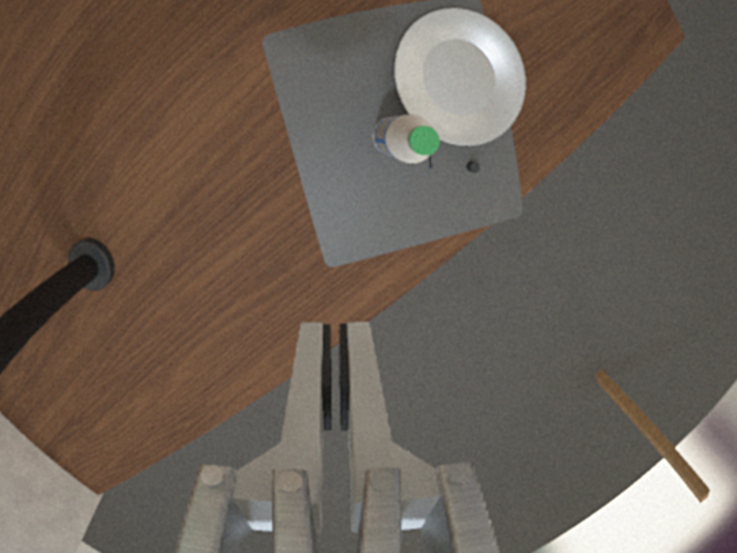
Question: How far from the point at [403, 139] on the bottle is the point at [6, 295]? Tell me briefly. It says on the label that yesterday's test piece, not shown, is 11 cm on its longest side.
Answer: roughly 80.1 cm

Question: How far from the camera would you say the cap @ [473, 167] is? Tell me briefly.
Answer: 51.7 cm or so.

